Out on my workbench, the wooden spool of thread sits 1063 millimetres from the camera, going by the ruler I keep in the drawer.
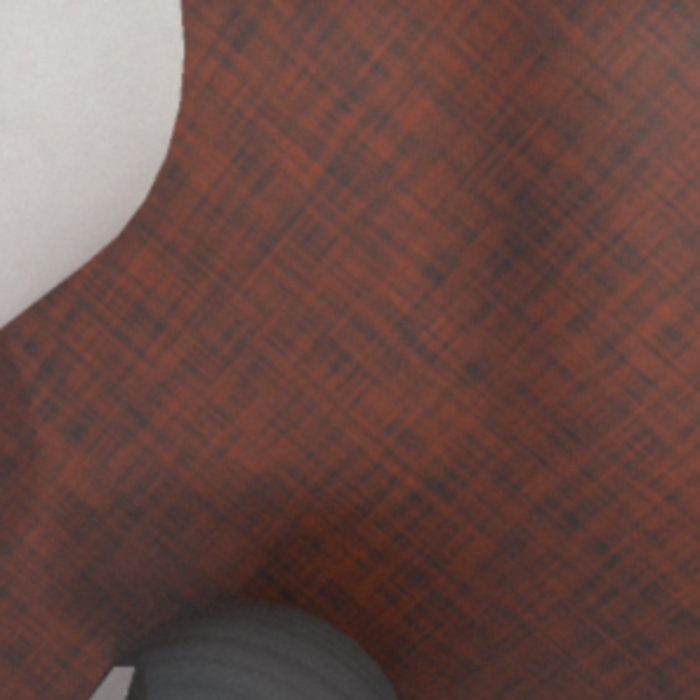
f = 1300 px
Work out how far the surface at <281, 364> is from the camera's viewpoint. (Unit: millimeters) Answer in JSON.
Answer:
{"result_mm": 189}
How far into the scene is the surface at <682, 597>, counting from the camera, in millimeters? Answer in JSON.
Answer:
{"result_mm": 186}
